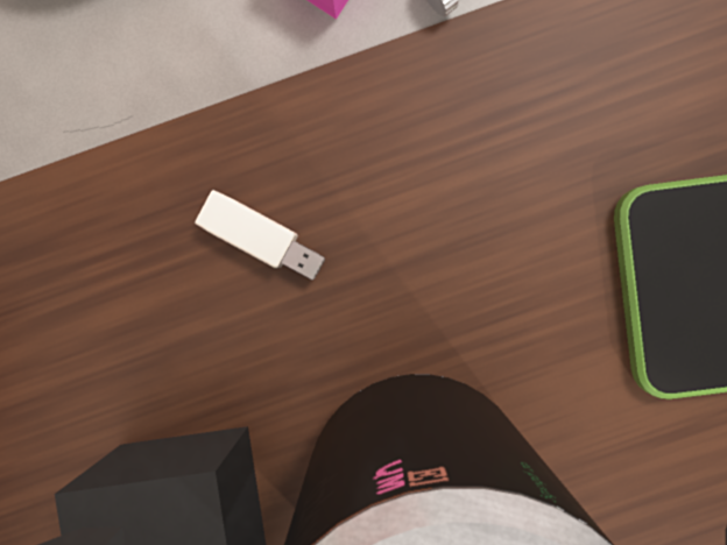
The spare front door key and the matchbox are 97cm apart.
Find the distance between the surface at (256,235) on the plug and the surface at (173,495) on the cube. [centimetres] 8.1
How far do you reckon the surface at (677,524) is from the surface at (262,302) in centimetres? 16
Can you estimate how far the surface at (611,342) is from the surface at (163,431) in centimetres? 15.5
